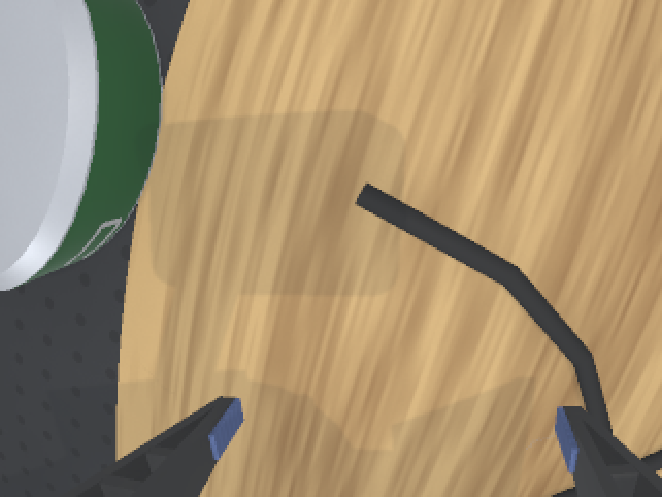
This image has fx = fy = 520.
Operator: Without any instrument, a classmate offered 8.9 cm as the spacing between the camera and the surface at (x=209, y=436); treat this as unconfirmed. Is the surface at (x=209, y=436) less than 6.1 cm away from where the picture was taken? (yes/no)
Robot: no
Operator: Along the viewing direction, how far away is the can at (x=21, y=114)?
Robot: The z-distance from the camera to the can at (x=21, y=114) is 9.5 cm.
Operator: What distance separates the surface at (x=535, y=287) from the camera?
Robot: The z-distance from the camera to the surface at (x=535, y=287) is 11.1 cm.
